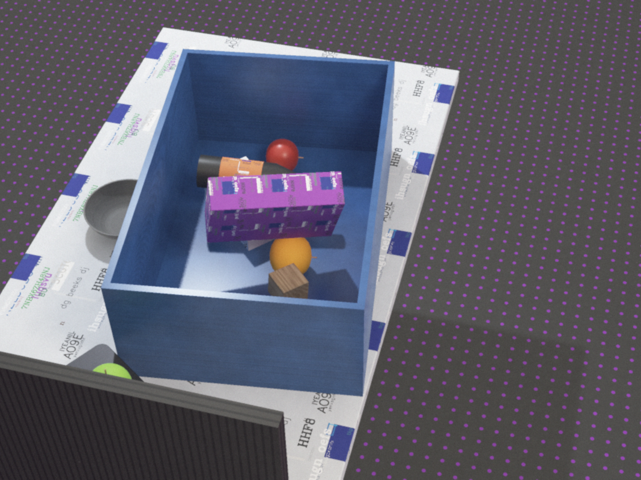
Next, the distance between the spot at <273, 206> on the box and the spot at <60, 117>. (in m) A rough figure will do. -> approximately 1.8 m
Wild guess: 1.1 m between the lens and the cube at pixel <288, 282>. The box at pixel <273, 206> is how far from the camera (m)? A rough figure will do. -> approximately 1.8 m
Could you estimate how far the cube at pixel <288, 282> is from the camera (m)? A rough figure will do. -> approximately 1.8 m
